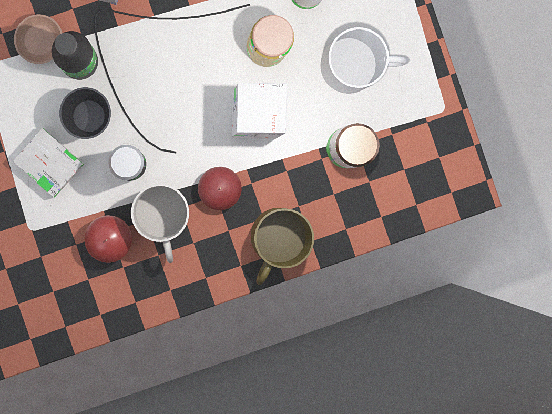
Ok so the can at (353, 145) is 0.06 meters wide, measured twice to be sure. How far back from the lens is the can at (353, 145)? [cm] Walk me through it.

Real size ≈ 6.0 cm (your figure)
Edge pixels: (347, 125), (358, 166)
Size in pixels = √((358 - 347)² + (166 - 125)²) = 42 px
Focal length ≈ 1200 px
Depth = focal length · real size / size in pixels = 1200 · 6.0 / 42 = 171.4 cm
